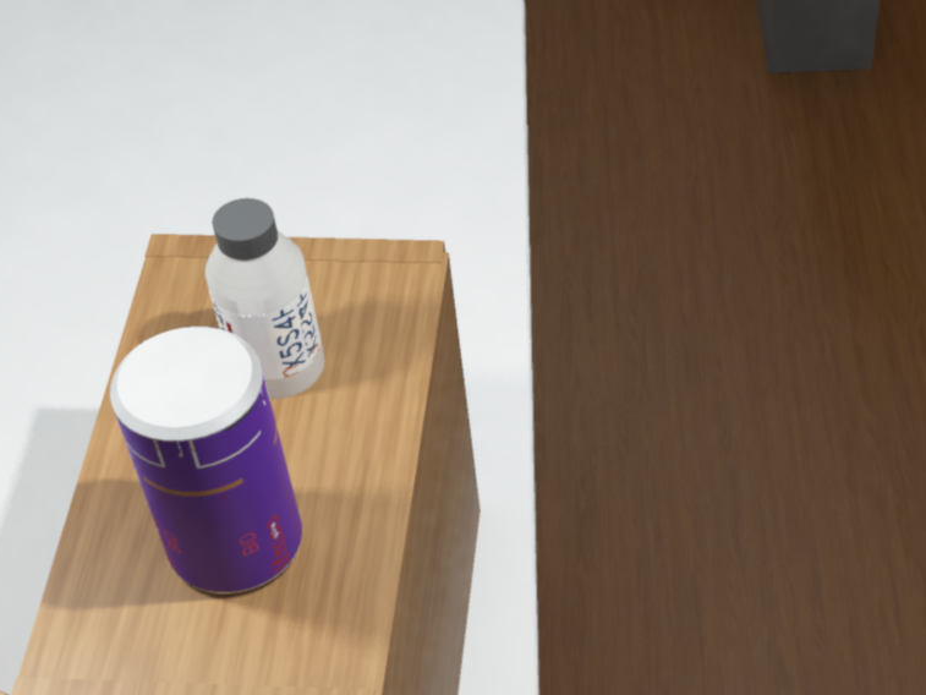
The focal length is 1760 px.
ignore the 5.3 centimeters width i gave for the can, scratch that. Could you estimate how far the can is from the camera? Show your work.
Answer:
Actual size: about 6.4 cm
Edge pixels: (140, 483), (280, 437)
Size in the image = sqrt((280 - 140)^2 + (483 - 437)^2) = 147 px
Depth = focal length * actual size / size in the image = 1760 * 6.4 / 147 = 76.6 cm
